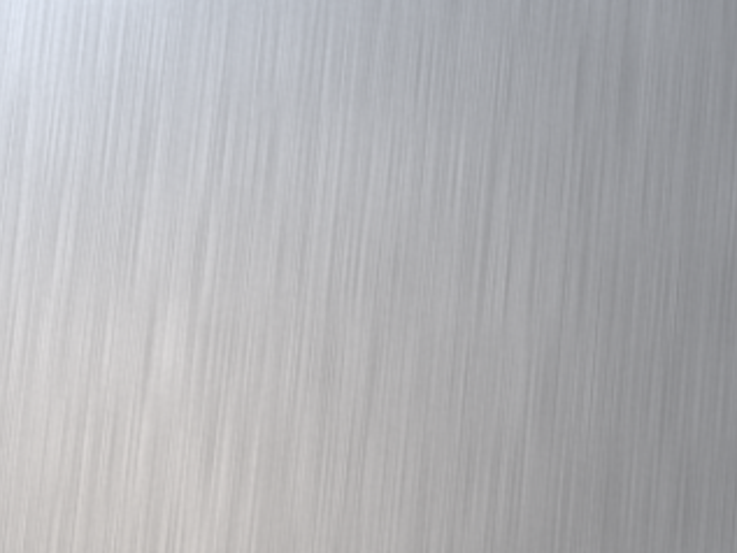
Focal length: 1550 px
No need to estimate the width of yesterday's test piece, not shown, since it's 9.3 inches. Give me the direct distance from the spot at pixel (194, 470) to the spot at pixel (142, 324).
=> 0.7 inches
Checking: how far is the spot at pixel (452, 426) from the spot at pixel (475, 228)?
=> 0.9 inches
